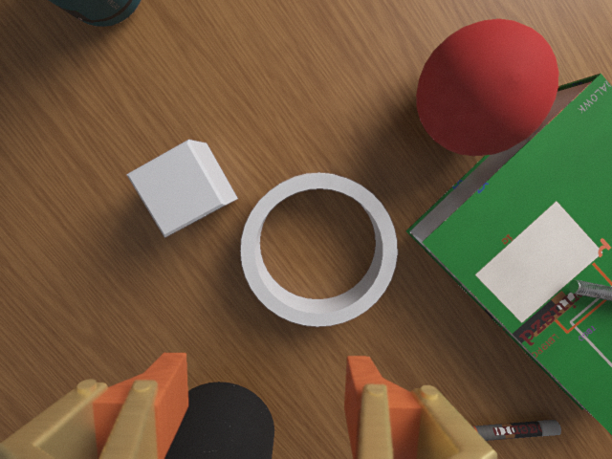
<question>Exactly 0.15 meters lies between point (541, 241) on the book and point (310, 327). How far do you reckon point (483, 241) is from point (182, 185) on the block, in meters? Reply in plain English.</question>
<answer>It comes to 0.169 meters.</answer>
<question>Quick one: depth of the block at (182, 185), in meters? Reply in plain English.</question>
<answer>0.202 meters from the camera.</answer>
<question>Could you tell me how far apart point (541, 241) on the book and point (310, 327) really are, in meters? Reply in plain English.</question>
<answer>I get 0.15 meters.</answer>
